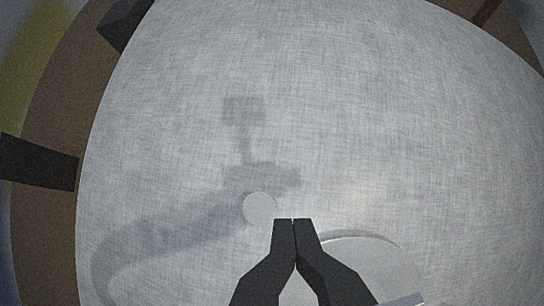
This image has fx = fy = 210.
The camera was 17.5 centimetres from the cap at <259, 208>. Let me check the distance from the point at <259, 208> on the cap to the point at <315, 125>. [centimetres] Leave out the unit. 10.4
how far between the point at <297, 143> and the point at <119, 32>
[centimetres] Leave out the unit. 138.7
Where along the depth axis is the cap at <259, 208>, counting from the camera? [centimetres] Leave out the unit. 17.5
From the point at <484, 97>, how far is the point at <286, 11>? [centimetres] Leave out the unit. 35.9
